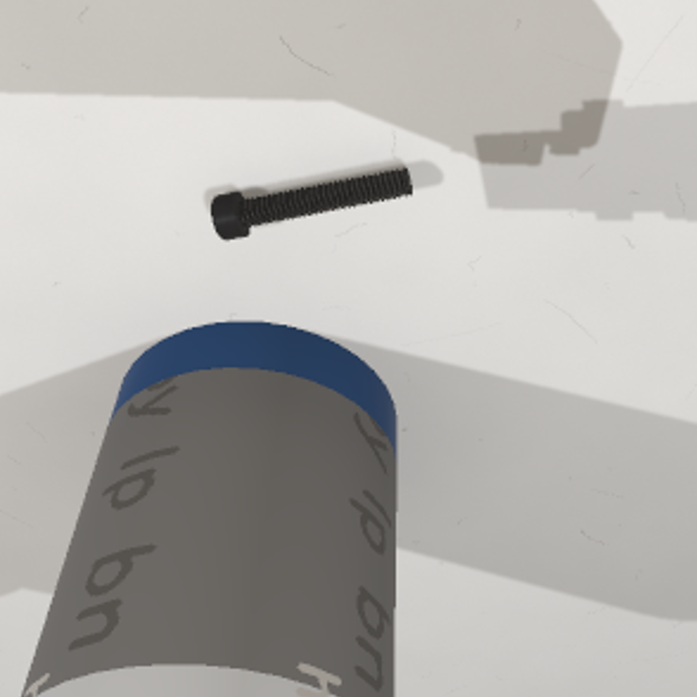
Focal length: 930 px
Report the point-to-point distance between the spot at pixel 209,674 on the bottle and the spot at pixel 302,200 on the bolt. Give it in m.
0.087
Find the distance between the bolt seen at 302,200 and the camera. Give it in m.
0.183
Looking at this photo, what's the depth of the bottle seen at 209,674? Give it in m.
0.155
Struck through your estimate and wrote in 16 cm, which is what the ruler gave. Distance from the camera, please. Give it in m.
0.16
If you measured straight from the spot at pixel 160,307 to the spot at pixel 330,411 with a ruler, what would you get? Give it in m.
0.047
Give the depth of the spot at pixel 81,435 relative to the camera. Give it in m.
0.253
